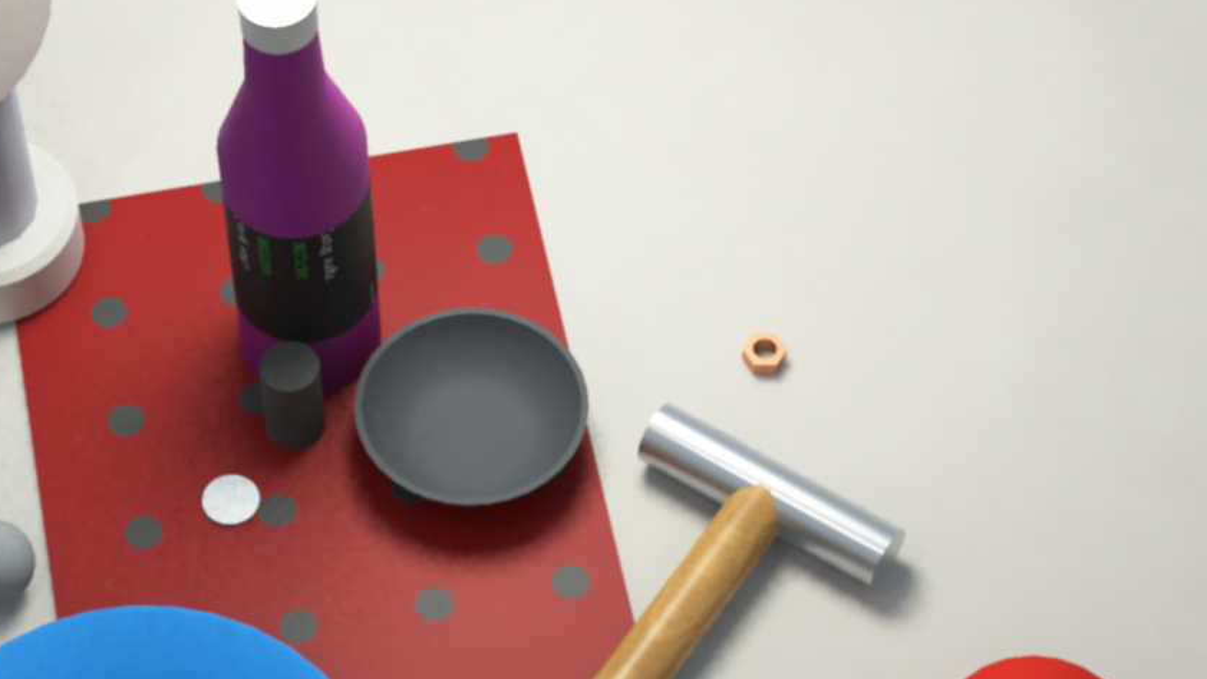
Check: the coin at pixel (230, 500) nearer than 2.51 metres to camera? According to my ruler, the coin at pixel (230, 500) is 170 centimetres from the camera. yes
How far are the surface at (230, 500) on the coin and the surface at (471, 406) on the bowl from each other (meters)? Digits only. 0.12
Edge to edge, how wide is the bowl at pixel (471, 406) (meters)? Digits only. 0.1
